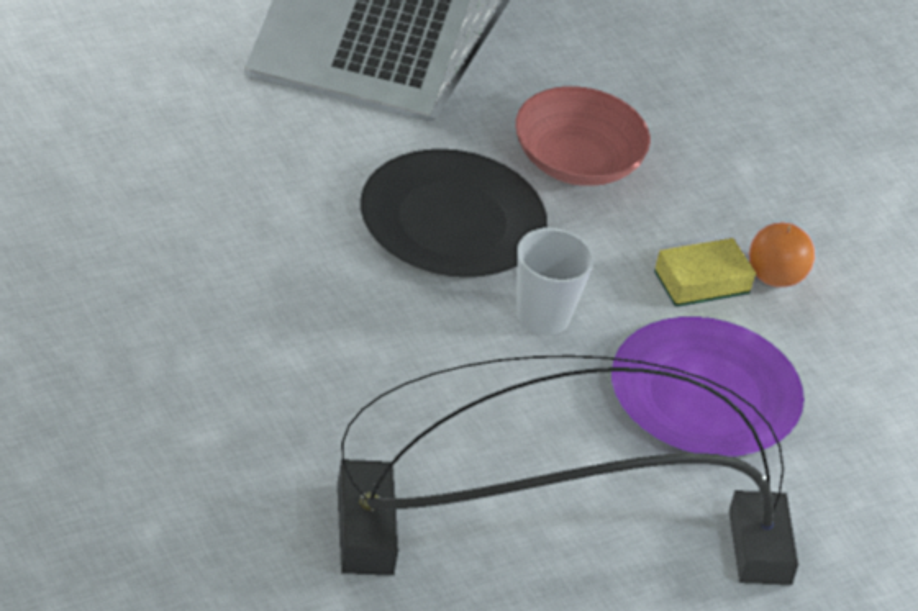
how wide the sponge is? 0.07 m.
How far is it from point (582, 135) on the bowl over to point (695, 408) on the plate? 0.46 m.
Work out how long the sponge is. 0.11 m.
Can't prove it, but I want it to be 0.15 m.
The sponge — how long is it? 0.11 m.
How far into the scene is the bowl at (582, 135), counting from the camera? 4.22 m.
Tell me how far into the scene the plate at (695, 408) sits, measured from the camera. 3.94 m.
